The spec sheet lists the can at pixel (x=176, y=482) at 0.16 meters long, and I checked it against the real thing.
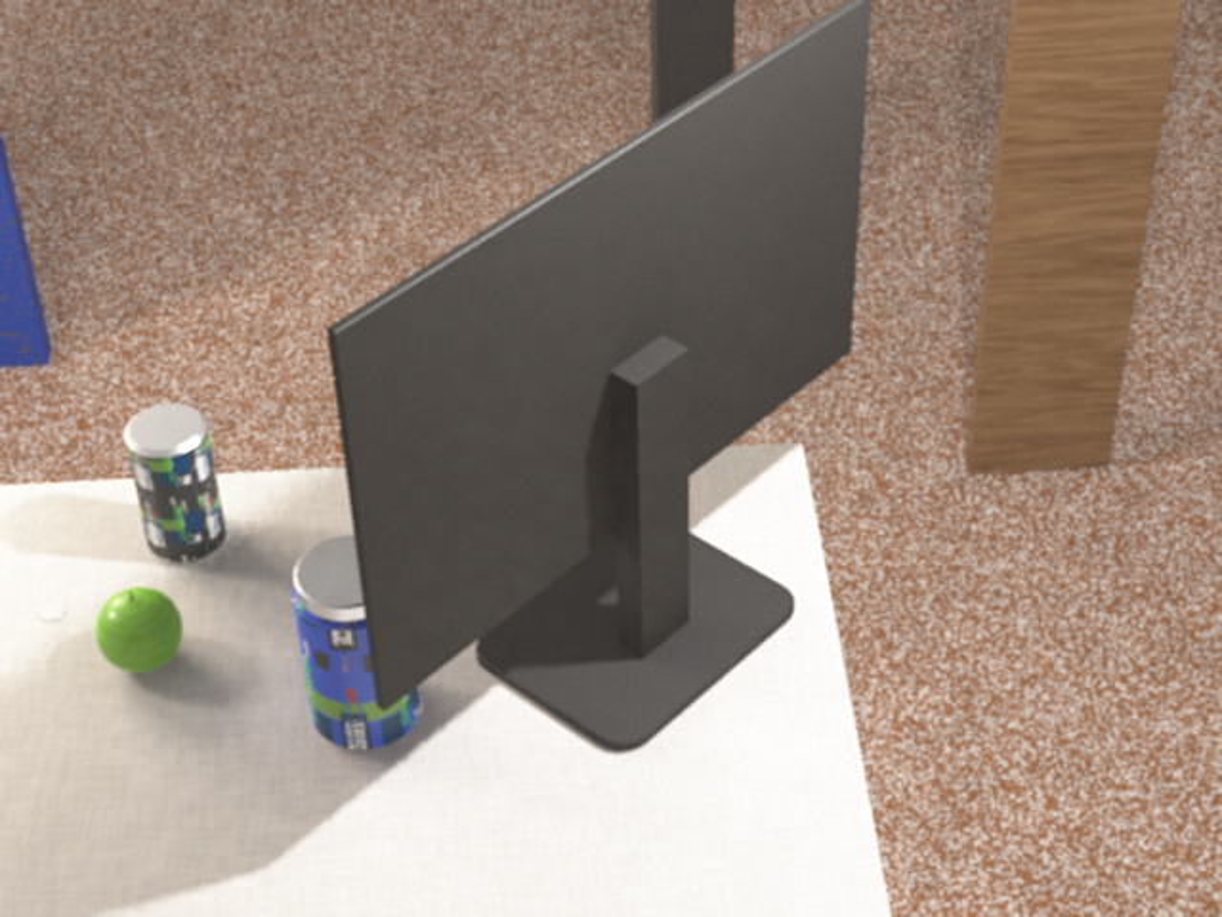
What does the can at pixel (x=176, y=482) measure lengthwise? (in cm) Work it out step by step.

True span ≈ 16.0 cm (given)
So the length is 16.0 cm.
